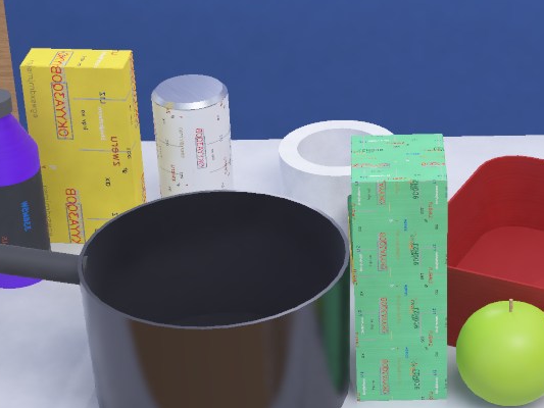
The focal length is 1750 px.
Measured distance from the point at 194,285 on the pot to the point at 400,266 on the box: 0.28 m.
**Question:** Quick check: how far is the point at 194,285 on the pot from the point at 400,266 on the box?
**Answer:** 0.28 m

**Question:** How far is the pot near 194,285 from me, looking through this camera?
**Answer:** 1.8 m

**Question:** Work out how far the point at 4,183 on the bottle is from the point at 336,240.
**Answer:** 0.37 m

